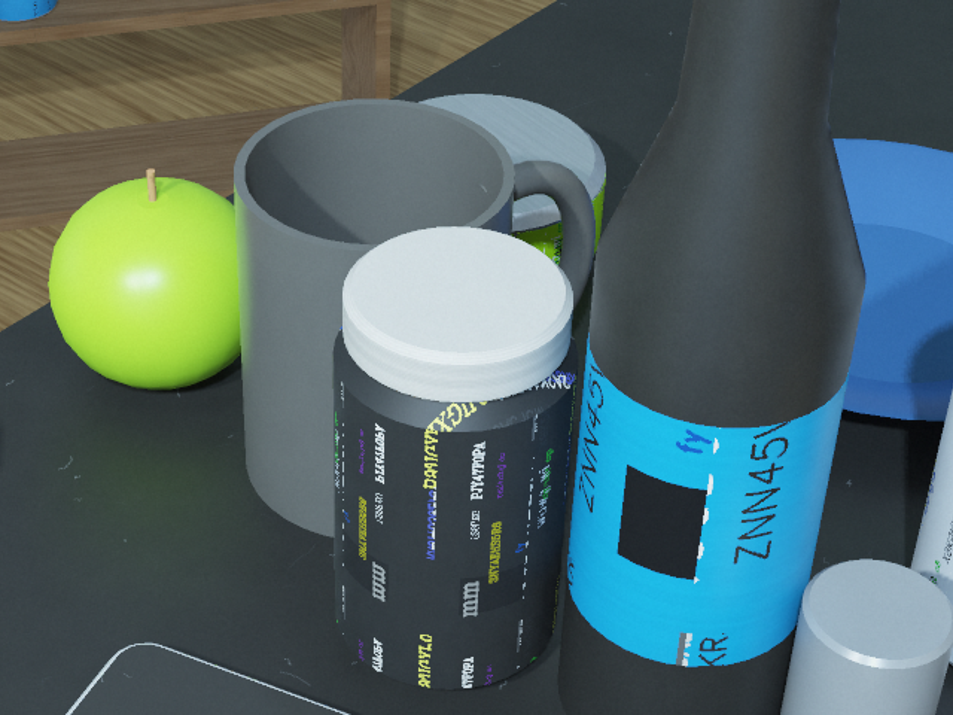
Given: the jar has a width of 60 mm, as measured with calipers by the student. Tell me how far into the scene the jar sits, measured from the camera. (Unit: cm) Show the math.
Actual size = 6.0 cm, as given
Edge pixels: (334, 458), (569, 458)
Size in the image = 569 − 334 = 235 px
Focal length ≈ 2010 px
Depth = focal length × actual size ÷ size in the image = 2010 × 6.0 ÷ 235 = 51.3 cm
